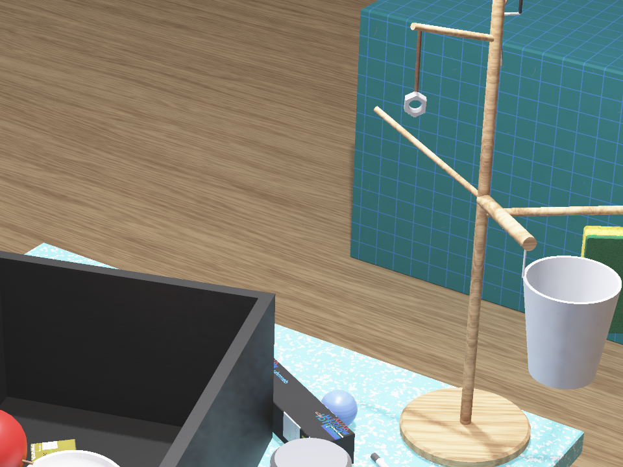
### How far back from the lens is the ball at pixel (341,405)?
6 ft

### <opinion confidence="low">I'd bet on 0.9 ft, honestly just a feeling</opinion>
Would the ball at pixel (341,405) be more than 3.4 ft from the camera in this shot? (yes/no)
yes

